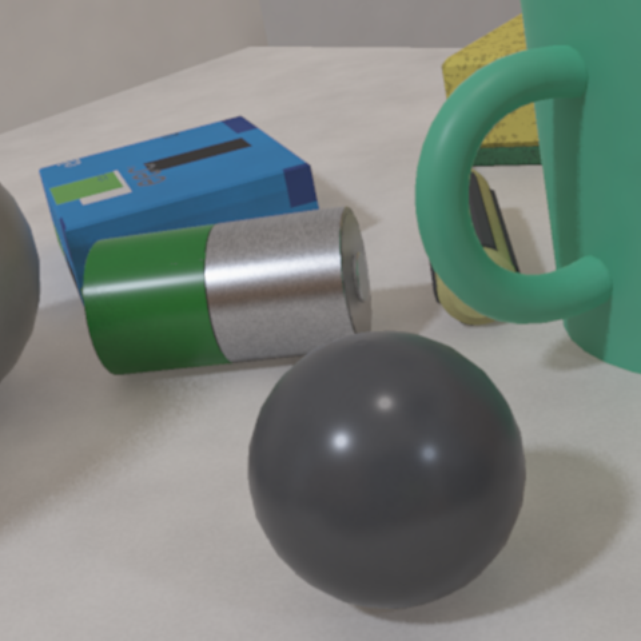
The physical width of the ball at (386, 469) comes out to 4.1 cm.
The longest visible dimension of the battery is 6.5 cm.
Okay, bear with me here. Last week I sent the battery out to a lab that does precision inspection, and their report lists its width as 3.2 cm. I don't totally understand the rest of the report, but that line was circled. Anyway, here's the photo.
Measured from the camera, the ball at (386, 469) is 18.6 cm away.
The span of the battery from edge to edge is 3.2 cm.
